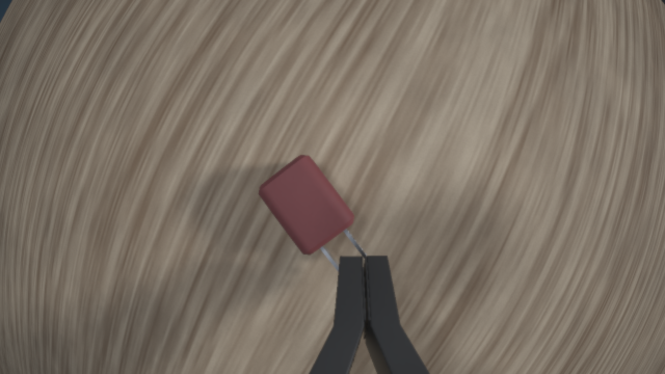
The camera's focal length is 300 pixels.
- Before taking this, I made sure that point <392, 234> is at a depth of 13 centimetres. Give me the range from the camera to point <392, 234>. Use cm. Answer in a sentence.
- The scene depth at point <392, 234> is 13 centimetres.
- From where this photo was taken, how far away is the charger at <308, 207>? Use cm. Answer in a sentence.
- The distance between the lens and the charger at <308, 207> is 11 centimetres.
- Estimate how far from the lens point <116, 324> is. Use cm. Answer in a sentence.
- The scene depth at point <116, 324> is 13 centimetres.
